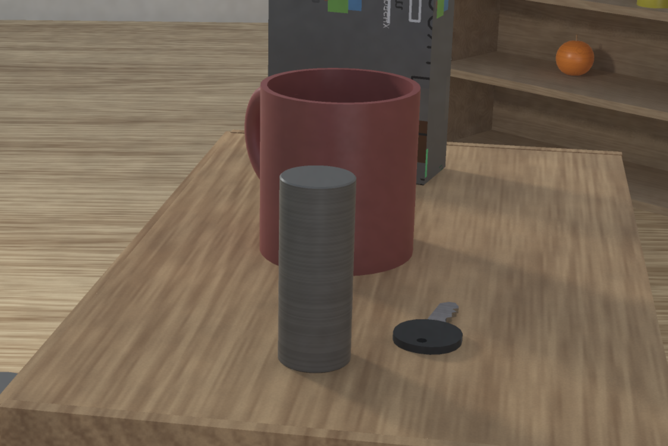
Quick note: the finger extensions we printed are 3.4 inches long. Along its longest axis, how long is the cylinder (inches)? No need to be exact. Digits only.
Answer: 3
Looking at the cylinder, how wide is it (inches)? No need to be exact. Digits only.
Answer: 1
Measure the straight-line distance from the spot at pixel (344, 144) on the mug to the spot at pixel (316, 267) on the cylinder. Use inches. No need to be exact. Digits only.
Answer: 4
